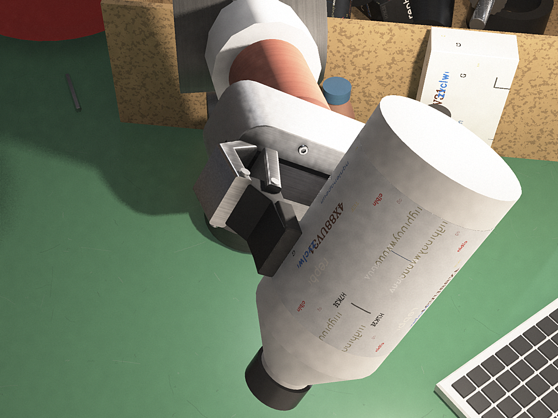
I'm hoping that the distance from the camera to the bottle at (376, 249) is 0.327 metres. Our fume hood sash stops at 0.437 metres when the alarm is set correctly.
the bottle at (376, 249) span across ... 0.063 metres
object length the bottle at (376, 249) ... 0.153 metres
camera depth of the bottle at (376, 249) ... 0.291 metres
